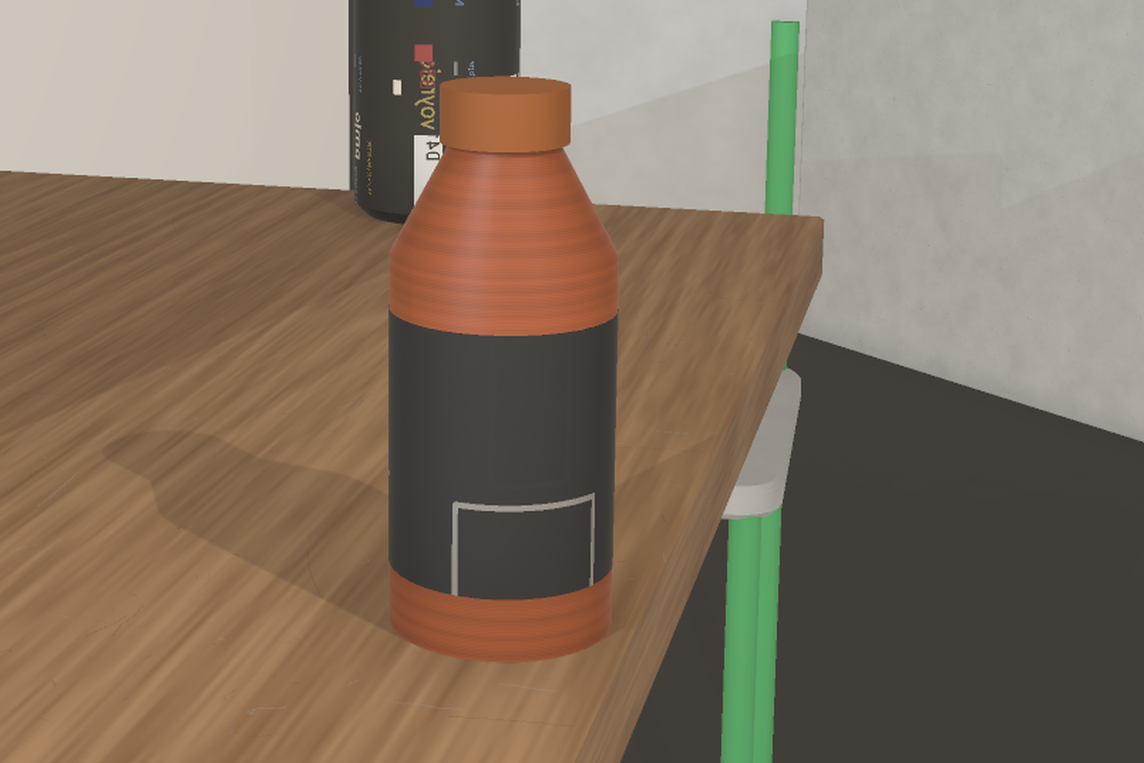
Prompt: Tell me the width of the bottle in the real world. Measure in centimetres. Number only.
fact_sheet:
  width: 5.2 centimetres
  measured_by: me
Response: 5.2

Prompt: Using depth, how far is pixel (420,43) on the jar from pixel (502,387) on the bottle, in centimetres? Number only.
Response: 48.4

